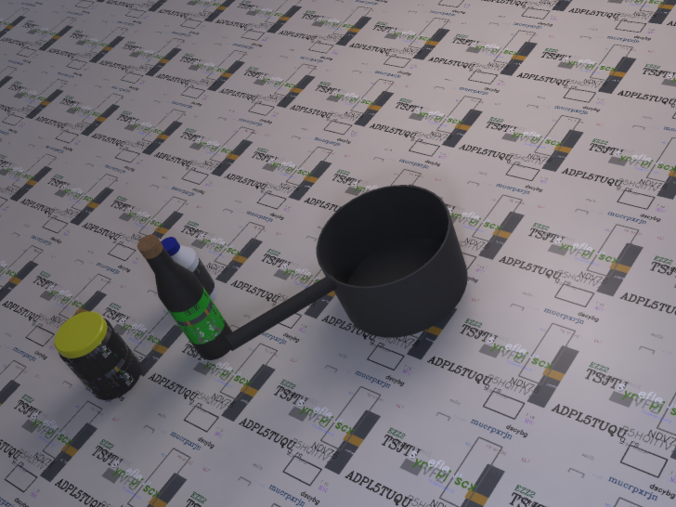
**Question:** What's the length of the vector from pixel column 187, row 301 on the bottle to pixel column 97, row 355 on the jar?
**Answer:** 0.16 meters.

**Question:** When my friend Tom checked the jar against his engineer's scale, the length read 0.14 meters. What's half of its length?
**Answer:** 0.07 meters.

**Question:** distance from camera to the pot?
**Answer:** 1.55 meters.

